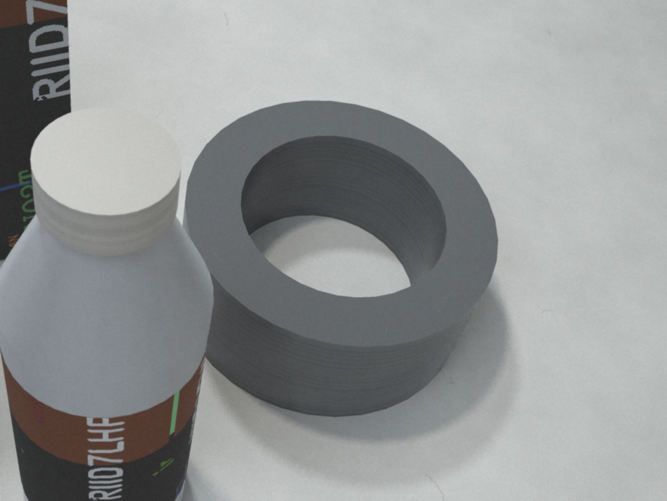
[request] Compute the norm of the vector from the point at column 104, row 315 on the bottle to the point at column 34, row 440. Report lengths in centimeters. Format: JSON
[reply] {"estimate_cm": 6}
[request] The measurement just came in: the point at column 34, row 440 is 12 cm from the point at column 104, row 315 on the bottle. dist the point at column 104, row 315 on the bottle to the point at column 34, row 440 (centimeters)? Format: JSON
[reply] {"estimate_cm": 12}
